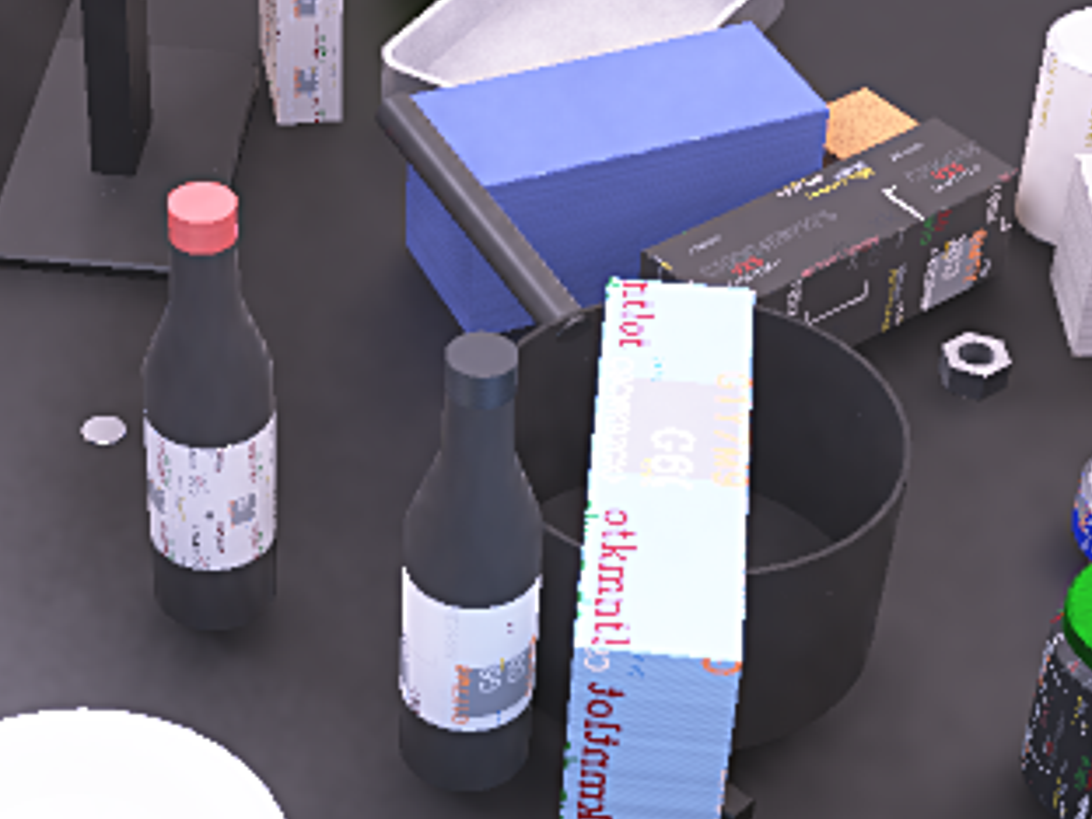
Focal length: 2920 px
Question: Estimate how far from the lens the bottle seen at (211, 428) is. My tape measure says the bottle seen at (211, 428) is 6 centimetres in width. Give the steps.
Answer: Actual span ≈ 6.0 cm (from the question)
Endpoints: (144, 408), (270, 403)
Span in the image = sqrt((270 - 144)^2 + (408 - 403)^2) = 126 px
Distance = focal length * actual span / span in the image = 2920 * 6.0 / 126 = 139.0 cm
